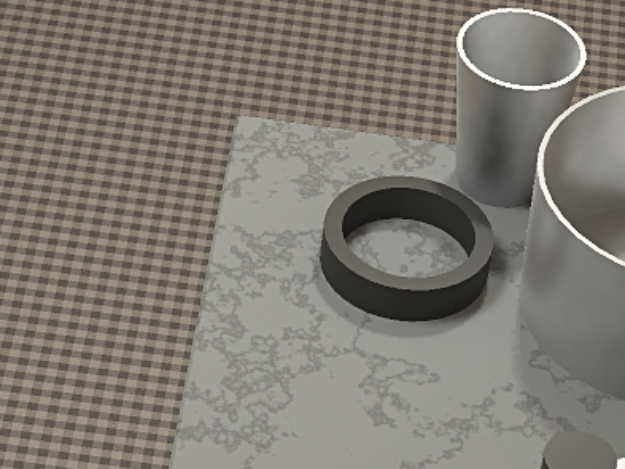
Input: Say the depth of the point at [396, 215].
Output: Approximately 1.85 m.
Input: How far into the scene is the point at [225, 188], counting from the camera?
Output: Approximately 1.86 m.
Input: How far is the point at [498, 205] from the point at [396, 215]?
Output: Approximately 0.06 m.
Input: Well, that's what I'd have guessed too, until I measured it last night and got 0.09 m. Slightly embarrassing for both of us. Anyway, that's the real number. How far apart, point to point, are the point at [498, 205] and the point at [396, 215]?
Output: 0.09 m.
